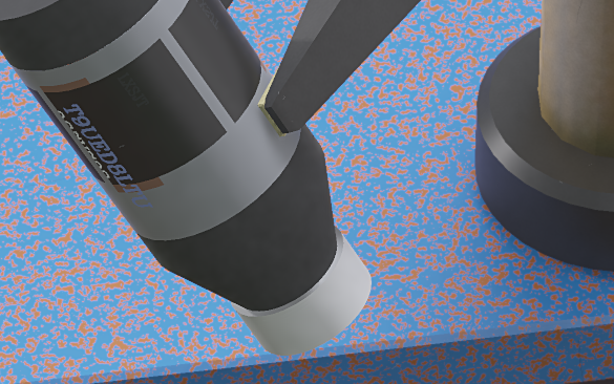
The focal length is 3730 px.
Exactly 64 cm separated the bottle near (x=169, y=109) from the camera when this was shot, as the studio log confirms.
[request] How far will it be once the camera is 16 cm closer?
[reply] 48 cm
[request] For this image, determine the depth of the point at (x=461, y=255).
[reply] 97 cm
